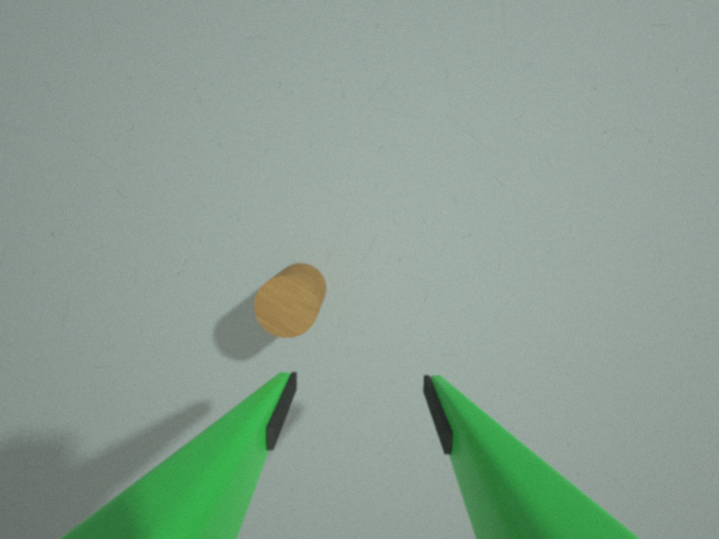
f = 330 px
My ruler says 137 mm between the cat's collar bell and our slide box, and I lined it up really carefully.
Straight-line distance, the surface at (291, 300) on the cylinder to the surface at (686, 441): 276 mm.
